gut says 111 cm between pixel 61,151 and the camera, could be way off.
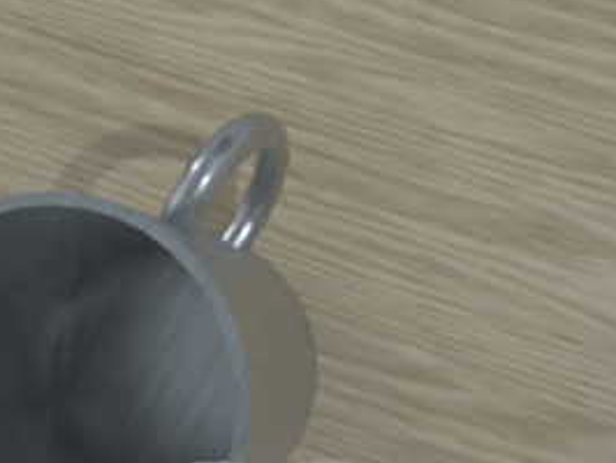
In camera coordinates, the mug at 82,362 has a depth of 30.6 cm.
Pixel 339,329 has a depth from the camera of 29.9 cm.
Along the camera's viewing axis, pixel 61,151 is 31.7 cm out.
